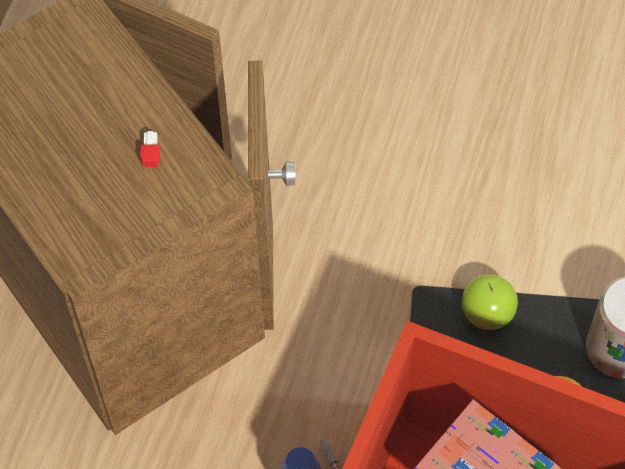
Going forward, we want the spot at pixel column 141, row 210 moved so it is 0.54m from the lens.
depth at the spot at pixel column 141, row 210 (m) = 1.51
